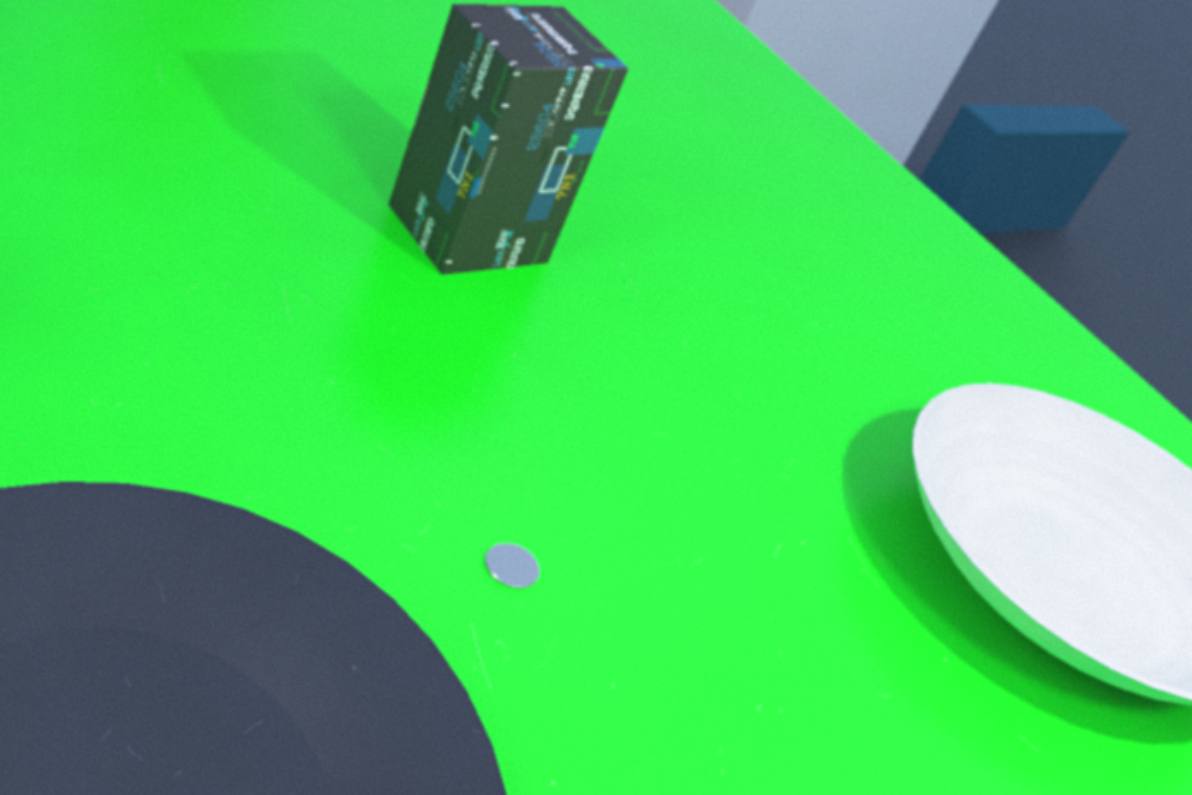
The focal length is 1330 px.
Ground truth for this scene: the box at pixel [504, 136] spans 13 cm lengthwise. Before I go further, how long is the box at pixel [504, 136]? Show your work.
True span = 13.0 cm, as given
No estimate is needed, so the answer is 13.0 cm.
